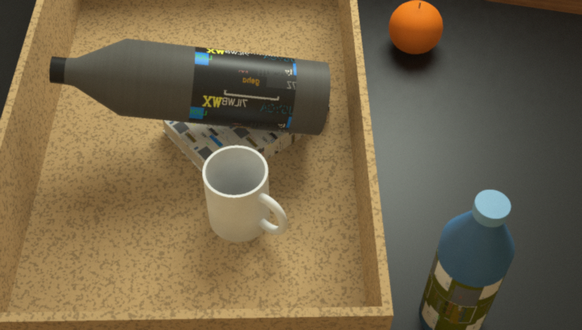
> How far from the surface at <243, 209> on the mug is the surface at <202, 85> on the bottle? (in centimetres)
That's roughly 14.5cm.
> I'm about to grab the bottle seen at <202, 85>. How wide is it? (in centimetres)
roughly 8.5cm
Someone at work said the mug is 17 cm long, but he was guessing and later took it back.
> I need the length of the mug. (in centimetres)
Approximately 10.7cm.
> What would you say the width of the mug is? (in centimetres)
About 6.8cm.
